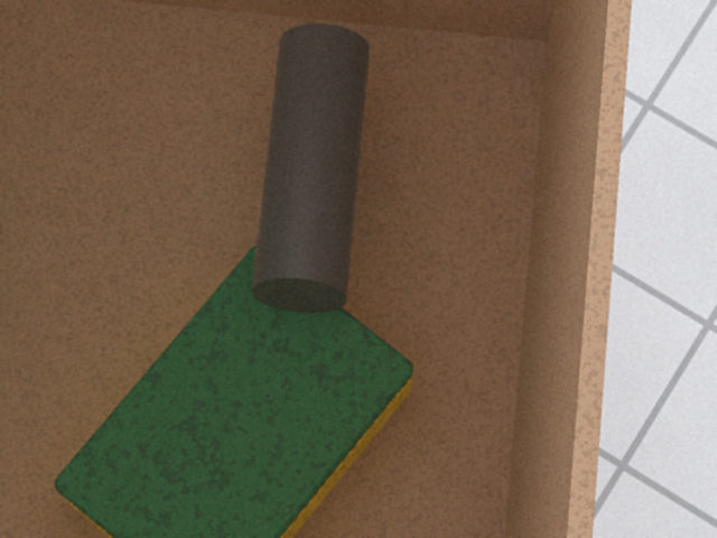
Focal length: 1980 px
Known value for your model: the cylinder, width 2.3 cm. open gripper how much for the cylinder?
2.3 cm
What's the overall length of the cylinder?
~7.4 cm
